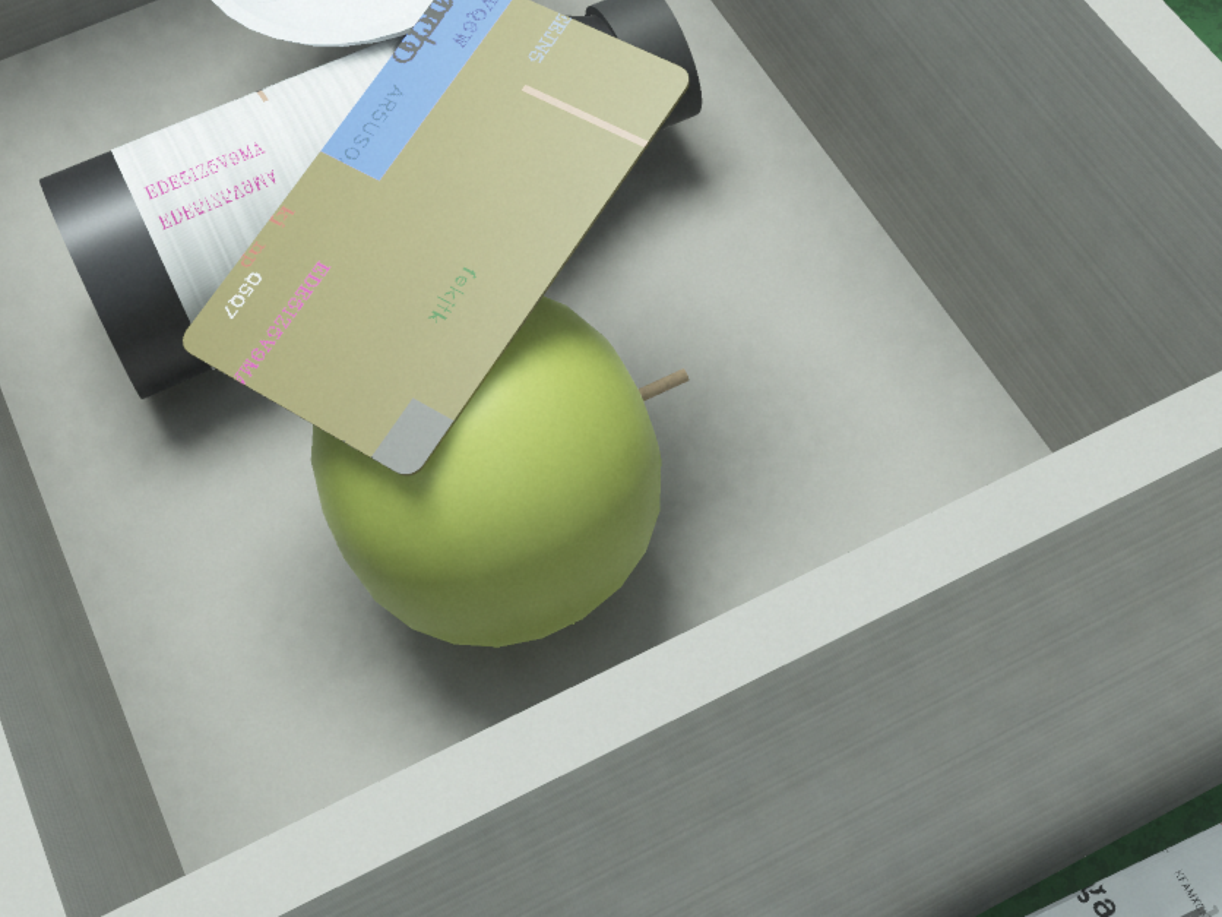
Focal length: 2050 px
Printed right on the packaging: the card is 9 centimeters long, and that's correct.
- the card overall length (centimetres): 9
